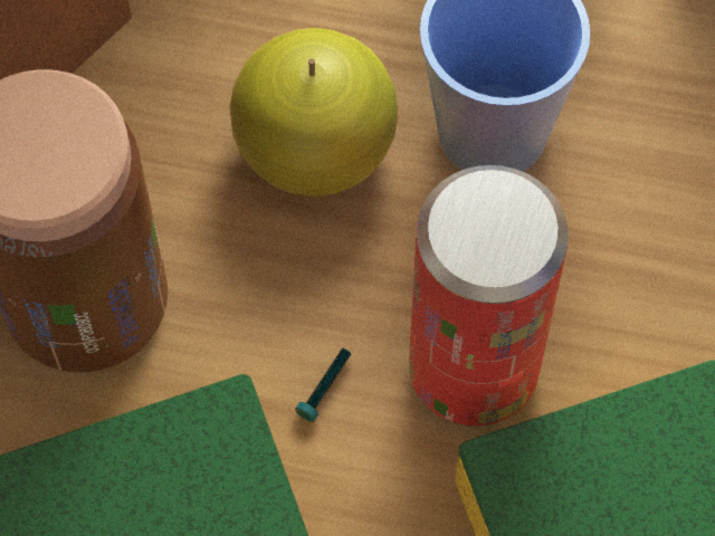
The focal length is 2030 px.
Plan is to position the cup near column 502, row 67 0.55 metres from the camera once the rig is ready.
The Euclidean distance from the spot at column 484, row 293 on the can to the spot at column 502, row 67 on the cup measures 0.194 metres.
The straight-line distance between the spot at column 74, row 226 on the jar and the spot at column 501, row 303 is 0.151 metres.
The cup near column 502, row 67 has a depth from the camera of 0.866 metres.
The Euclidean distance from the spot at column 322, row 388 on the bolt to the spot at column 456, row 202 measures 0.138 metres.
